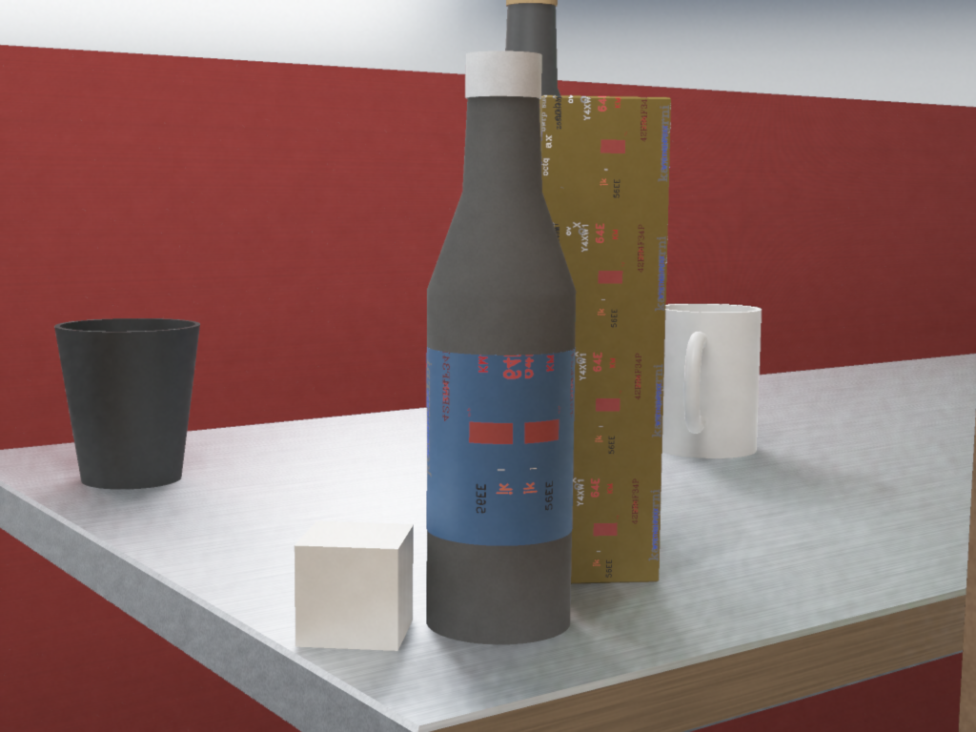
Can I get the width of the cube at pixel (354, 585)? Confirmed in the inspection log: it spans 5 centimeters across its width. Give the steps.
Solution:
Actual size = 5.0 cm (as stated)
There's nothing to calculate: the width is 5.0 cm.
